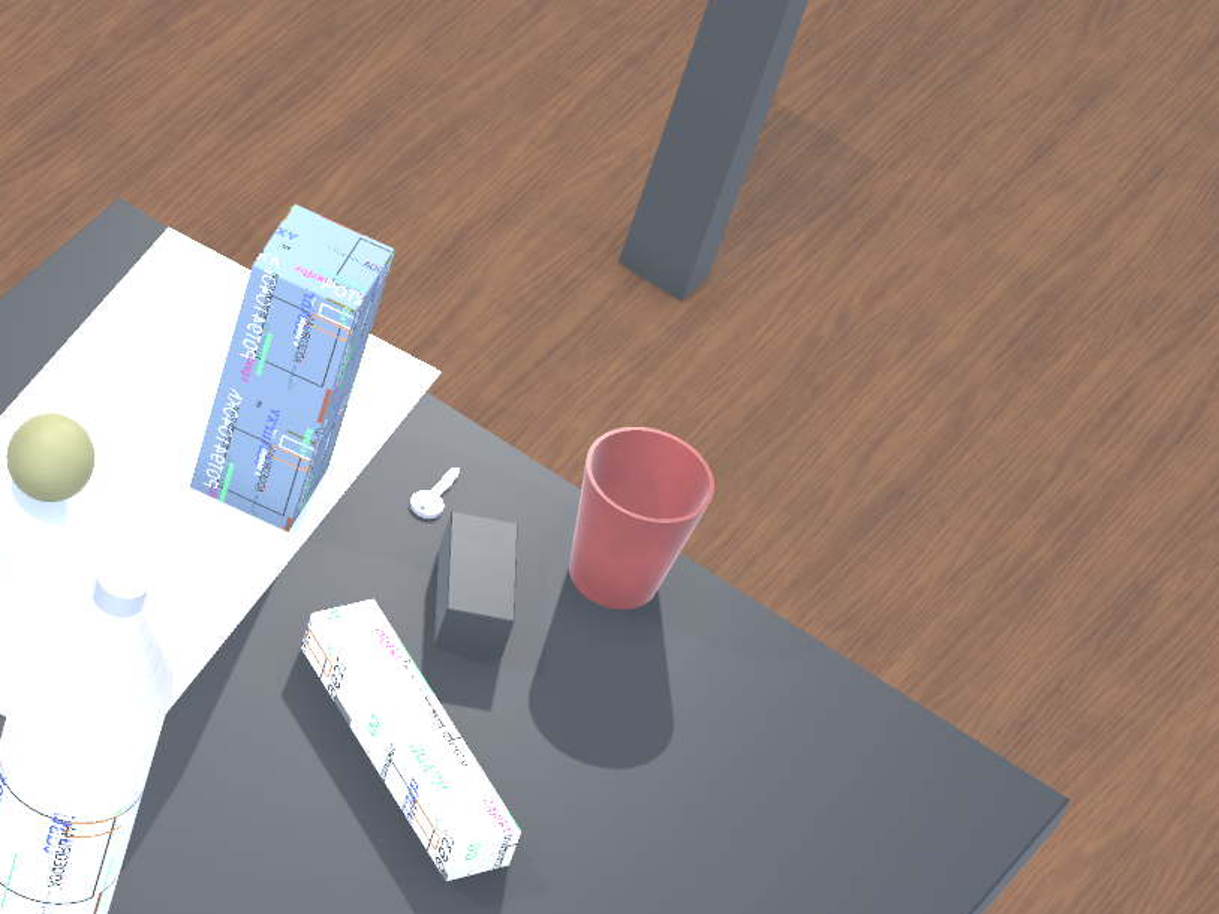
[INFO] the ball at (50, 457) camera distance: 12.4 ft
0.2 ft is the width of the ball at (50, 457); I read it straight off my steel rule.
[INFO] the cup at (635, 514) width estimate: 0.3 ft
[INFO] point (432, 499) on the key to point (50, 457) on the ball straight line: 1 ft
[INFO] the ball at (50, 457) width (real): 0.2 ft
